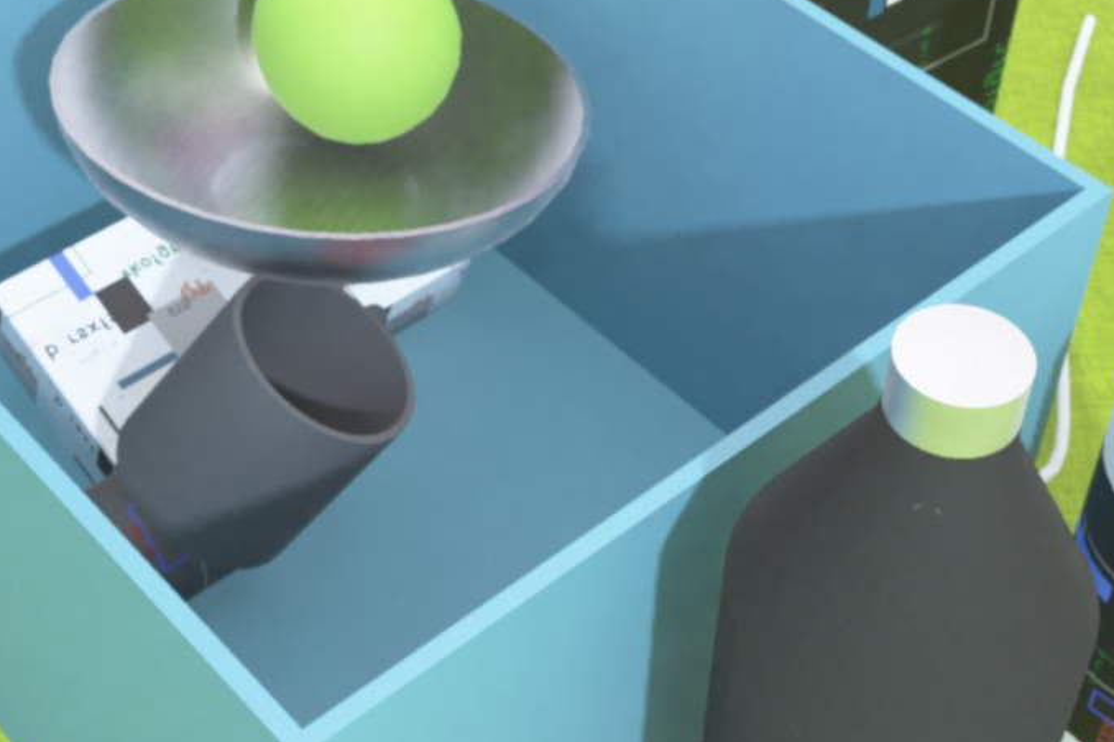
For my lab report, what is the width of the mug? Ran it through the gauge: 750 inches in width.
About 3 inches, going by the photo. Is 750 inches a typo?

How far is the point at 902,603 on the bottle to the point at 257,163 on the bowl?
14 inches

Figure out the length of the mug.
4 inches

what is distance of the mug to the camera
26 inches

